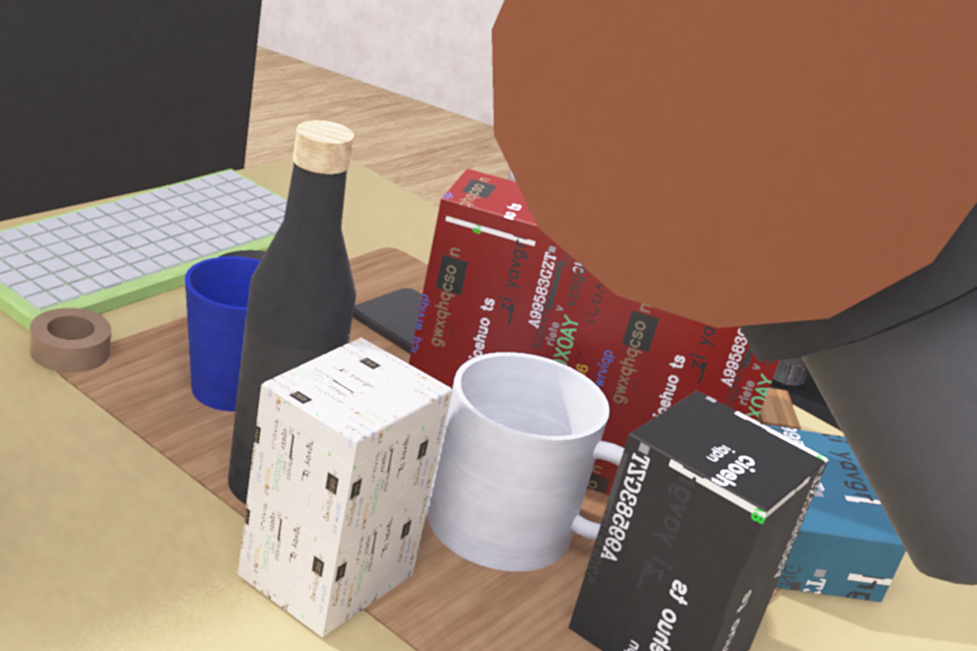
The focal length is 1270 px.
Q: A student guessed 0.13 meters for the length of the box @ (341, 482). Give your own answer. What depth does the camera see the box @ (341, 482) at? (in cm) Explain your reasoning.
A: Physical size ≈ 15.4 cm
Opposite edges: (305, 625), (367, 342)
Apparent size = sqrt((367 - 305)^2 + (625 - 342)^2) = 290 px
Depth = focal length * physical size / apparent size = 1270 * 15.4 / 290 = 67.4 cm
